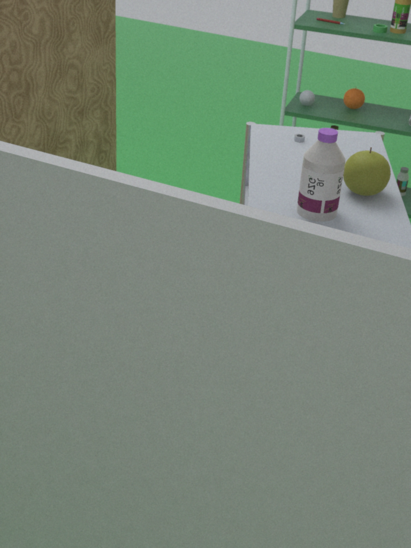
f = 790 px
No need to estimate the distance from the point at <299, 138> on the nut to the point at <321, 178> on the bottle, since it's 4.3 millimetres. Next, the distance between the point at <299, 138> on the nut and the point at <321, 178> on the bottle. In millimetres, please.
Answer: I think there's been a mix-up: it looks like 333 millimetres, not 4.3 millimetres.
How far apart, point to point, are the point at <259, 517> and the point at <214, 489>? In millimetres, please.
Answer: I get 59 millimetres.
